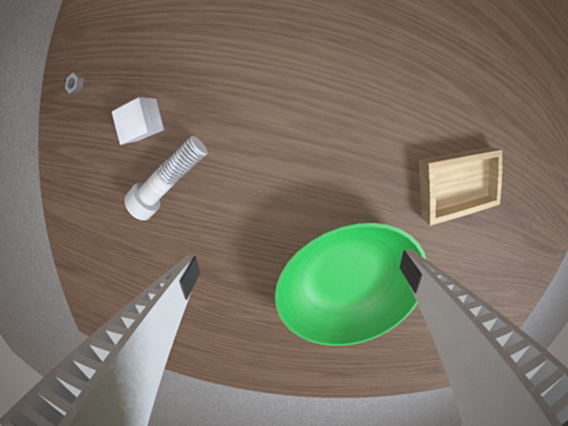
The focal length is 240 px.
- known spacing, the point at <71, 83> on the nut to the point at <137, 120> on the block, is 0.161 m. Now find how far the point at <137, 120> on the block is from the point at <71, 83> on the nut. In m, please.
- I get 0.161 m.
